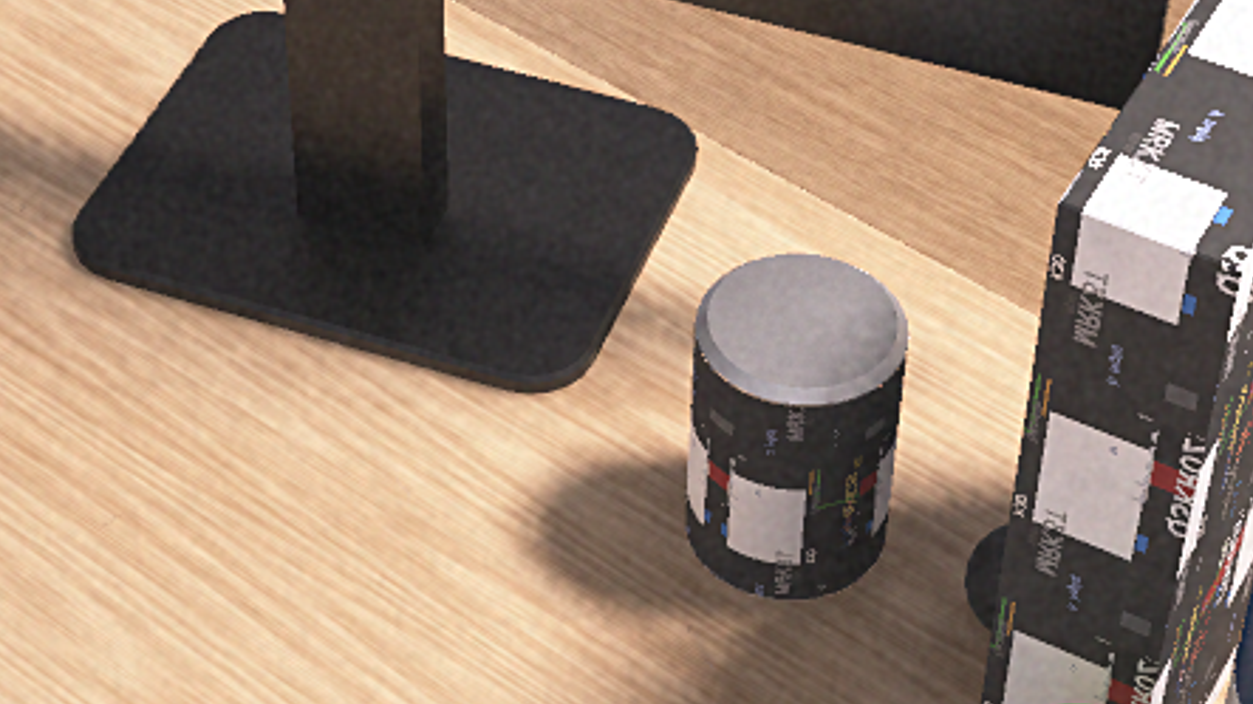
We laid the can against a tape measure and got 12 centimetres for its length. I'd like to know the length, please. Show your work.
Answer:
Physical size ≈ 12.0 cm (given)
So the length is 12.0 cm.
